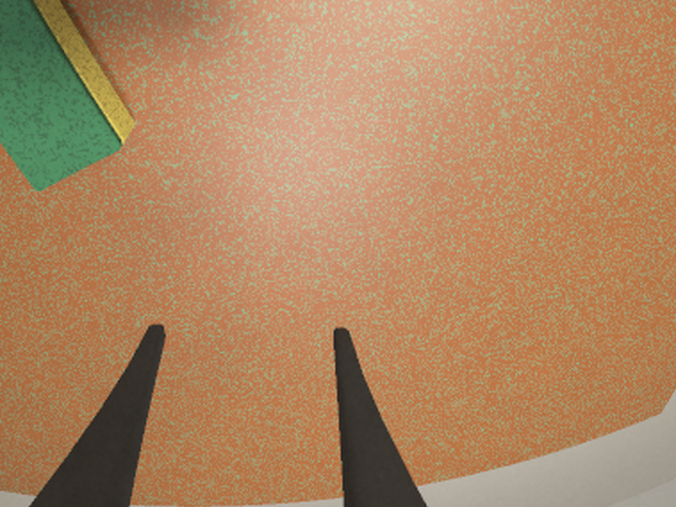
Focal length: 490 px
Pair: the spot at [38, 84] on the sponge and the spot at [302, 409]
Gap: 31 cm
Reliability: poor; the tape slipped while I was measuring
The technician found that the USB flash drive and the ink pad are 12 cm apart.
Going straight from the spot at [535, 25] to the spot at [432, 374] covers 33 cm.
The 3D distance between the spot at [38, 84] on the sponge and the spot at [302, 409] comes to 39 cm.
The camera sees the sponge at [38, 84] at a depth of 22 cm.
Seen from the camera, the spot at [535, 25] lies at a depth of 25 cm.
